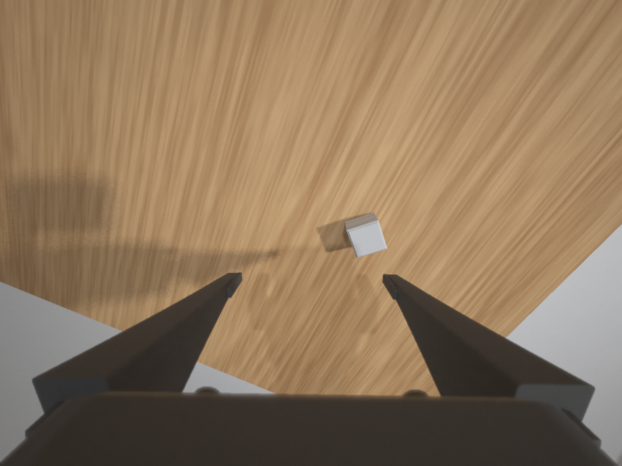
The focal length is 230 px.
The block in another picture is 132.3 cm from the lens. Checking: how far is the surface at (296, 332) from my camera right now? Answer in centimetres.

23.3 cm

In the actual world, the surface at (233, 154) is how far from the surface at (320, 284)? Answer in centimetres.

13 cm

